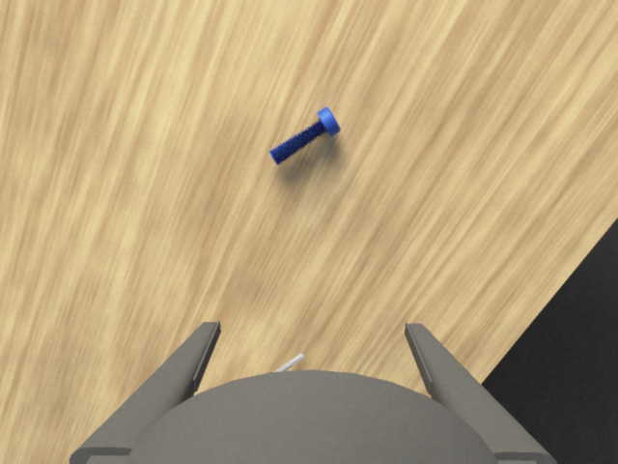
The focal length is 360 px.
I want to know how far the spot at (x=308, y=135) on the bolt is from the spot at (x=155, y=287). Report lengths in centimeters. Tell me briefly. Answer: The distance is about 14.2 centimetres.
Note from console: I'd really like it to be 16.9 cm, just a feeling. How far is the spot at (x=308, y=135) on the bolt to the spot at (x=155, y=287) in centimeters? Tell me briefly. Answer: The distance is about 14.2 centimetres.
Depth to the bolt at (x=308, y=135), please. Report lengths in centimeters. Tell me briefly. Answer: About 19.7 centimetres from the camera.
